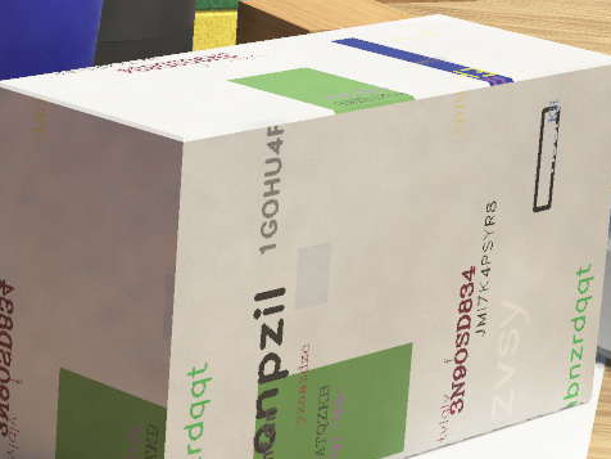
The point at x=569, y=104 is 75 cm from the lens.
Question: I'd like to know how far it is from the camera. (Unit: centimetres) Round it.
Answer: 75 cm

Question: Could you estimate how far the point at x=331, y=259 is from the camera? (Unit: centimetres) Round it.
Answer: 70 cm

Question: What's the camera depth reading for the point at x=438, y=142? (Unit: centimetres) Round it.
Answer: 71 cm

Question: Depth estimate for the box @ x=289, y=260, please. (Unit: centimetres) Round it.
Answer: 68 cm

